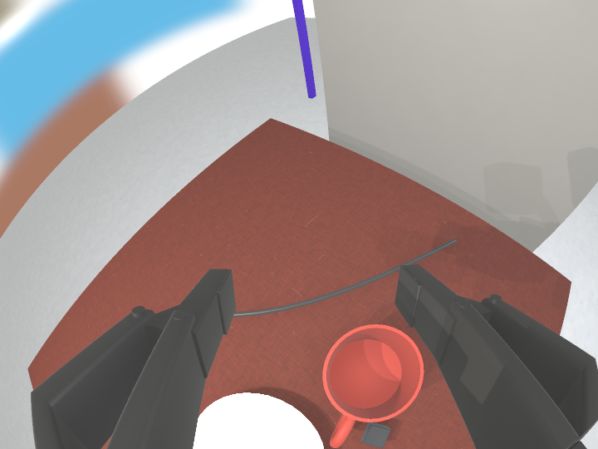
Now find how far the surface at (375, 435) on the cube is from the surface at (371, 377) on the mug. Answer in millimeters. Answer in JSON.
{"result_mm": 65}
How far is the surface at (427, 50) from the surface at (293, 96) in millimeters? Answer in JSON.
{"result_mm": 2129}
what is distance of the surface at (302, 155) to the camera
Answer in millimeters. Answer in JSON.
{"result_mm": 435}
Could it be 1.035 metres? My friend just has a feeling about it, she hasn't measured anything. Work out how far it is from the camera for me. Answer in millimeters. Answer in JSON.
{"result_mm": 435}
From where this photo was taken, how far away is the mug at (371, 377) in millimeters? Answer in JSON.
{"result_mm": 235}
